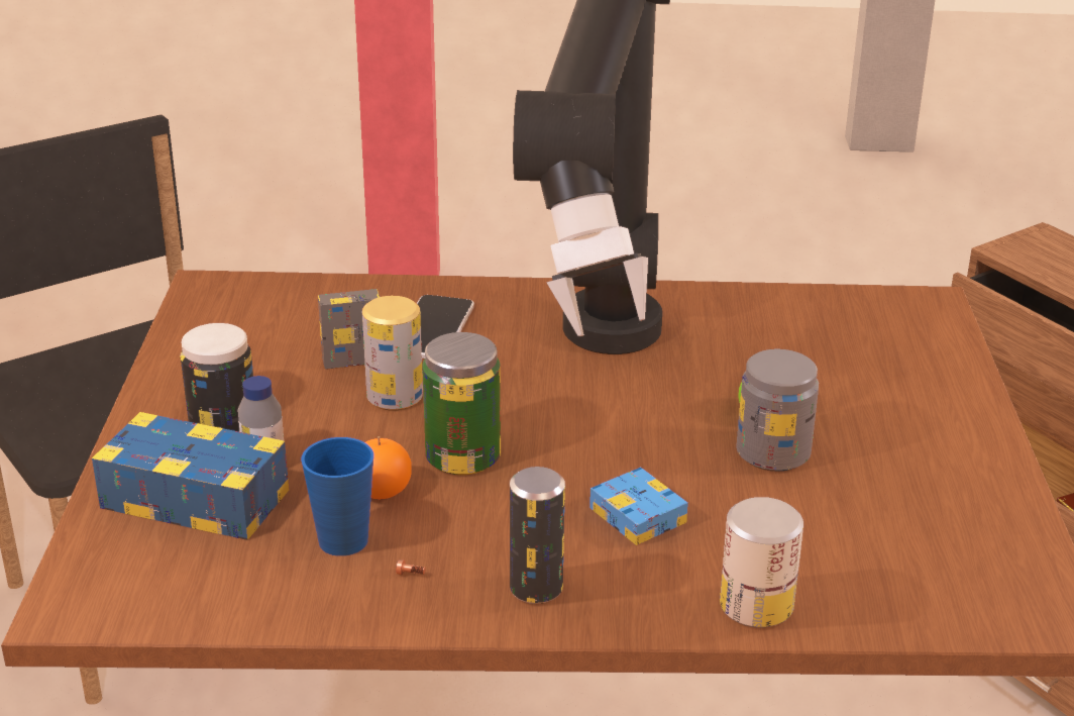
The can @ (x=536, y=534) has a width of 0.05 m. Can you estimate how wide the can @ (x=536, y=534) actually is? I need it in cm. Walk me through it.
True size ≈ 5.0 cm, as given
Answer: 5.0 cm
